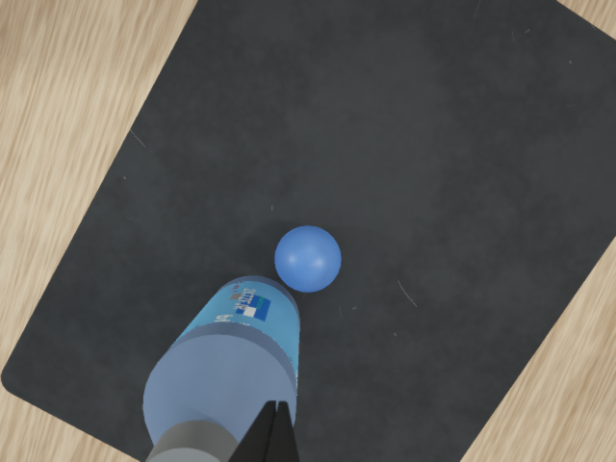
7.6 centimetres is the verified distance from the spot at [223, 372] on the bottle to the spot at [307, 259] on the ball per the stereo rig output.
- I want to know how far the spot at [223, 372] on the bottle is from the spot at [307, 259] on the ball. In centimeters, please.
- 7.6 centimetres
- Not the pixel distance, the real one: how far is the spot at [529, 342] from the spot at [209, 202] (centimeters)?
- 20.9 centimetres
